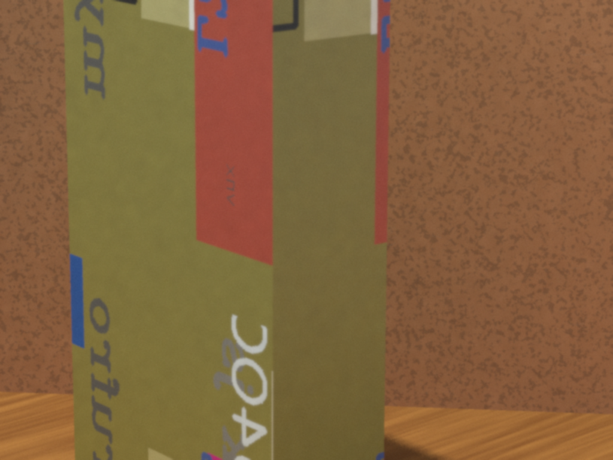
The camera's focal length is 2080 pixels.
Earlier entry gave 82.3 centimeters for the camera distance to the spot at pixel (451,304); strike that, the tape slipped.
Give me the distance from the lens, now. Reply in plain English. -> Along the camera's viewing axis, the spot at pixel (451,304) is 61.7 centimeters out.
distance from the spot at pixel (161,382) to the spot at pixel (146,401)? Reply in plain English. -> The direct distance between the spot at pixel (161,382) and the spot at pixel (146,401) works out to 1 centimeter.
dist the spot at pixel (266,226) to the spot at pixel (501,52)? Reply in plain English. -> A string stretched from the spot at pixel (266,226) to the spot at pixel (501,52) would measure 13.3 centimeters.
